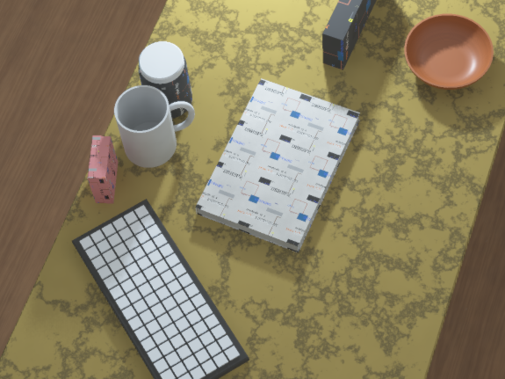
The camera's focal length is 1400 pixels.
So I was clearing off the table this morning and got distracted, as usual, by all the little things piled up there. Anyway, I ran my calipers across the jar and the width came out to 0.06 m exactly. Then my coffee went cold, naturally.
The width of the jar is 0.06 m.
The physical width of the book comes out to 0.14 m.
